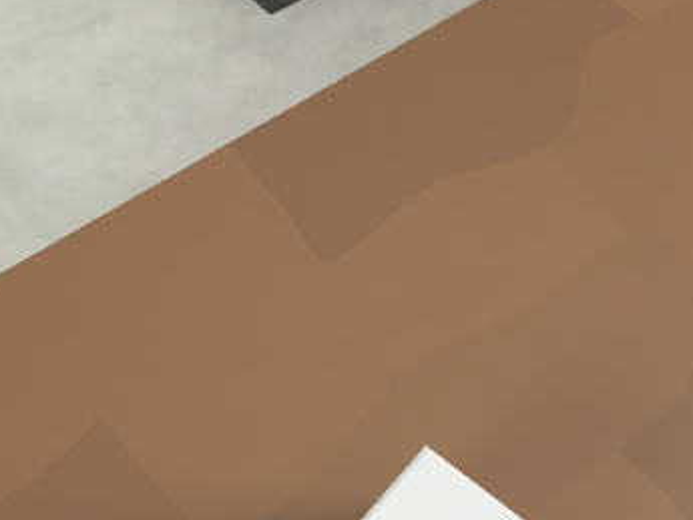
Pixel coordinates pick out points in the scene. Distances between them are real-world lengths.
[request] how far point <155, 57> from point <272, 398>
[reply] 113.3 cm
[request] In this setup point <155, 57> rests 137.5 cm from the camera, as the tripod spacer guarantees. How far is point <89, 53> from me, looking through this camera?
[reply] 137.3 cm
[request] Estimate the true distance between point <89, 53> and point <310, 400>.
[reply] 115.7 cm
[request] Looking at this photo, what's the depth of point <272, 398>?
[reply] 31.2 cm
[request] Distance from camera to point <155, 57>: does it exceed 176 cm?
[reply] nope
